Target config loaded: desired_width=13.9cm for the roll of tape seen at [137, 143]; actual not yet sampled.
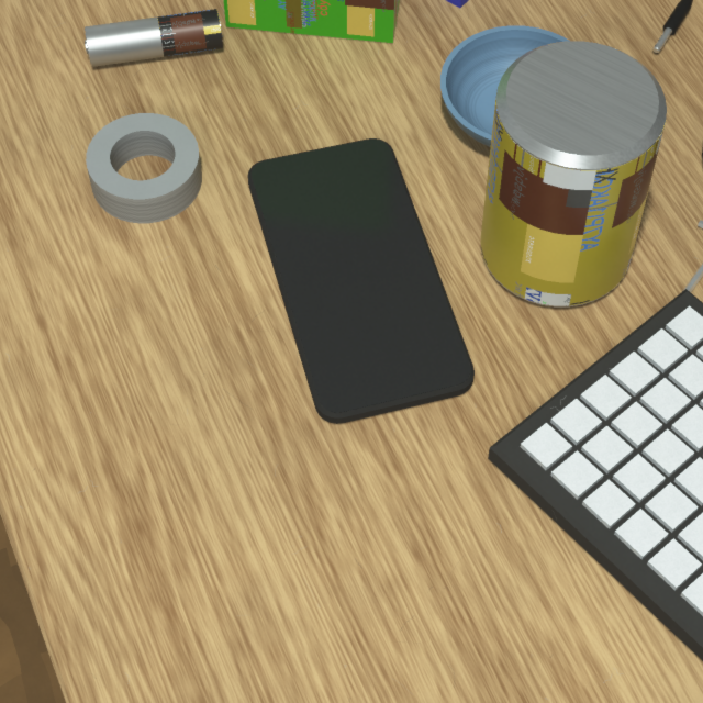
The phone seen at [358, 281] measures 7.5cm across.
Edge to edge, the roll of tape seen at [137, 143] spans 5.4cm.
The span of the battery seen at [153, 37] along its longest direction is 7cm.
